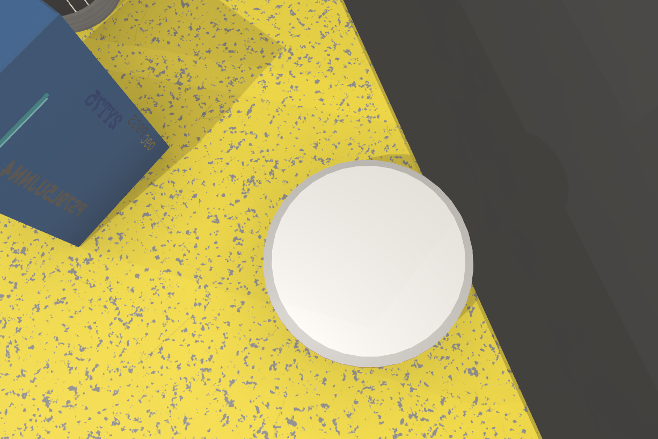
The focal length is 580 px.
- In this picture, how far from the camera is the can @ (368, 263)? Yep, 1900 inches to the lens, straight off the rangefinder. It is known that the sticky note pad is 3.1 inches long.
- I think there's been a mix-up: it looks like 9.1 inches, not 1900 inches.
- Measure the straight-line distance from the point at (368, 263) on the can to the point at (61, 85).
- 5 inches
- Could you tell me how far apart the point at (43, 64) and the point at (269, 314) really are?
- 5.4 inches
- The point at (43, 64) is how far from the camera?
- 7.2 inches
